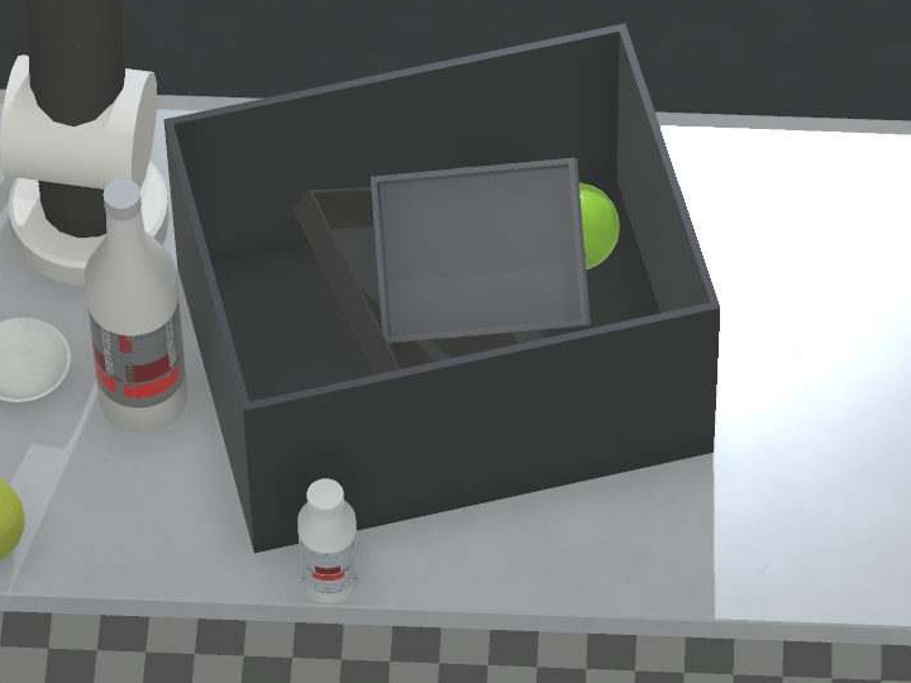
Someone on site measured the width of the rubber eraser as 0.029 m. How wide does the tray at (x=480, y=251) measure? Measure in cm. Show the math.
Depth ~ 459.3 cm
Edges: (377, 259), (582, 241)
Apparent size = sqrt((582 - 377)**2 + (259 - 241)**2) = 206 px
Focal length ~ 5550 px
Real size = depth * apparent size / focal length = 459.3 * 206 / 5550 = 17.0 cm
